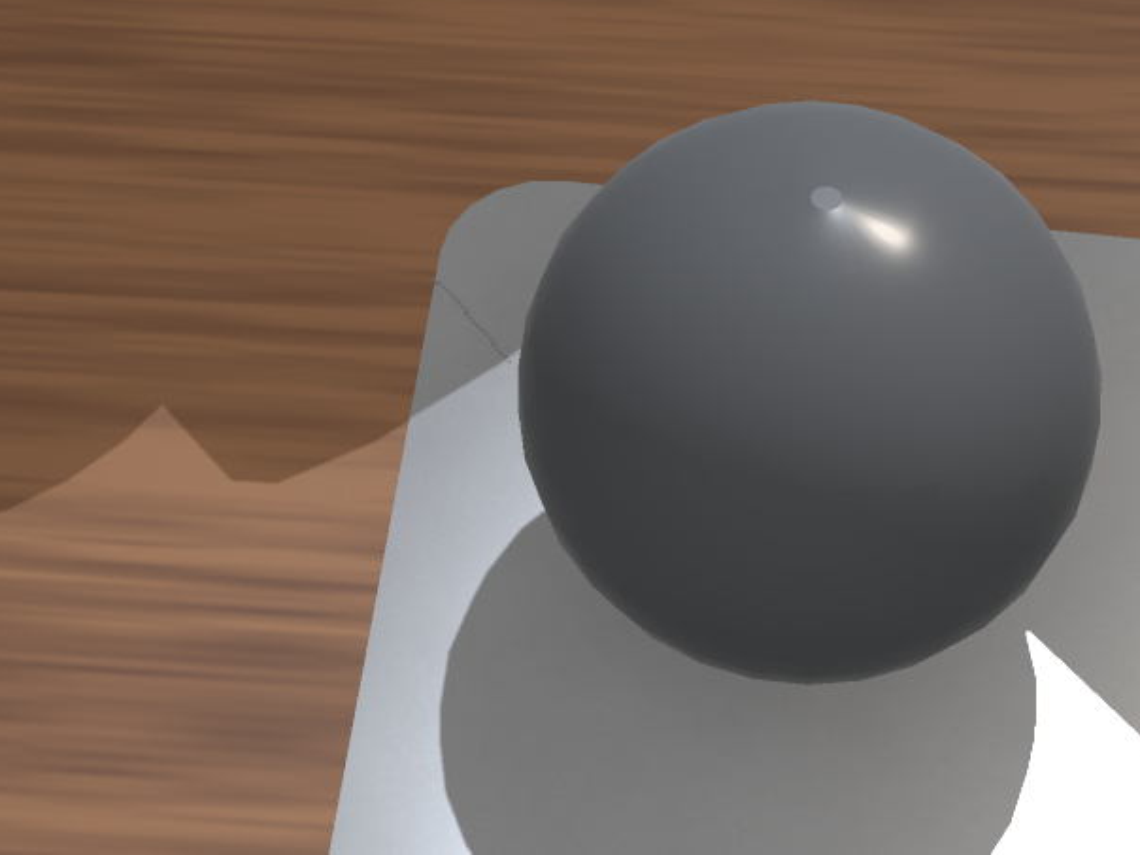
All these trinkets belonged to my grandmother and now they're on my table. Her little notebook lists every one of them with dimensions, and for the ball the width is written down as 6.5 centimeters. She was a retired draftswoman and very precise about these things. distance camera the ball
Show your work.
Real size ≈ 6.5 cm (as stated)
Opposite edges: (603, 186), (1016, 599)
Apparent size = √((1016 - 603)² + (599 - 186)²) = 584 px
Focal length ≈ 3900 px
Depth = focal length × real size / apparent size = 3900 × 6.5 / 584 = 43.4 cm
